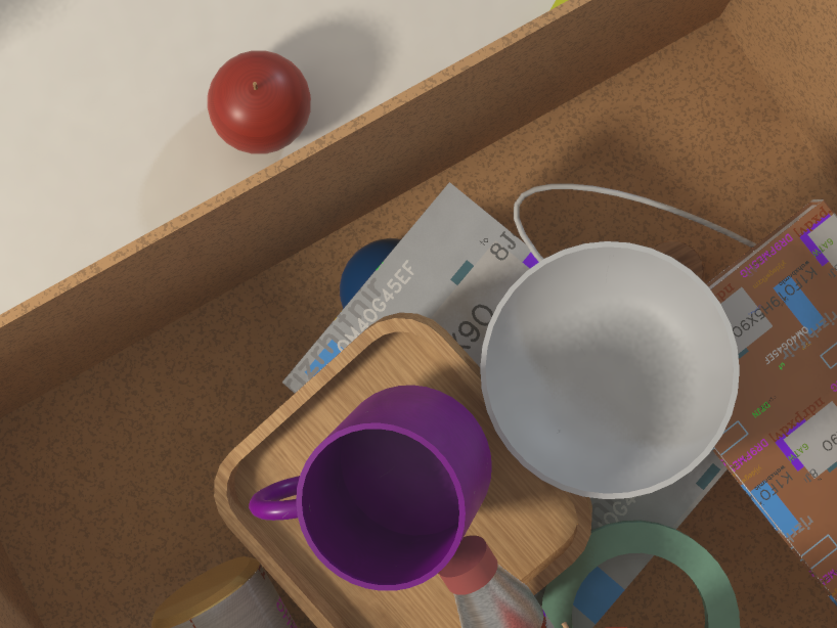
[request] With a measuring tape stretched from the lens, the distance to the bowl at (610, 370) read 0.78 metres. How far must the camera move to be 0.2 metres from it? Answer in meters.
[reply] 0.58 metres
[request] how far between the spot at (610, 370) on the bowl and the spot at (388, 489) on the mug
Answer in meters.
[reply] Approx. 0.125 metres
